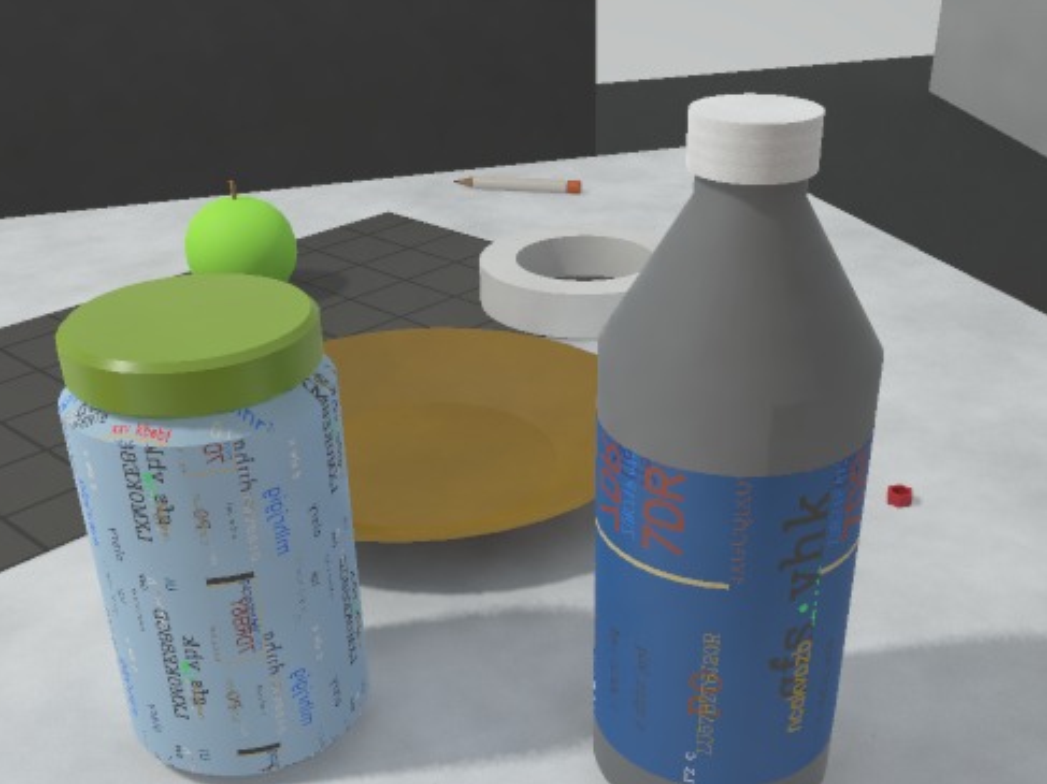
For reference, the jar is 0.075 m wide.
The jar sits 0.342 m from the camera.
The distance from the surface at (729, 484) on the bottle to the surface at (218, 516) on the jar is 0.141 m.
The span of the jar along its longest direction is 0.156 m.
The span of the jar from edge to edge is 0.075 m.
